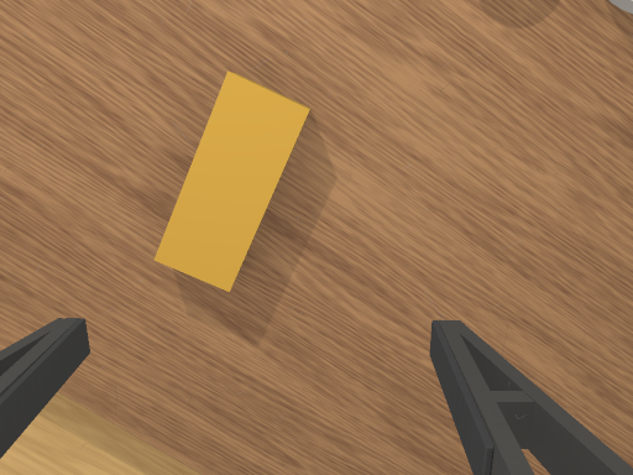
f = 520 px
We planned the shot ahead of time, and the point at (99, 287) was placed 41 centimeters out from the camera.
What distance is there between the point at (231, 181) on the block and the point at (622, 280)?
30.8 centimeters

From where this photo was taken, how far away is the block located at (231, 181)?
35.5 centimeters

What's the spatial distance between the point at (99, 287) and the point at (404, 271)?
24.1 centimeters

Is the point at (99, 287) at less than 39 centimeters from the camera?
no

